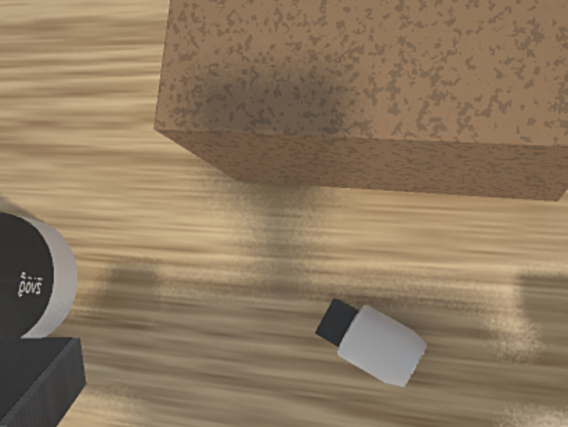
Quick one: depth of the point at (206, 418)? Looks like 22.4 cm.
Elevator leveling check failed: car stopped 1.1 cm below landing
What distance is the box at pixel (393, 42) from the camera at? The box at pixel (393, 42) sits about 15.8 cm away.
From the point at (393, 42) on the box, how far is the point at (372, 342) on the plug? Looks like 9.2 cm.
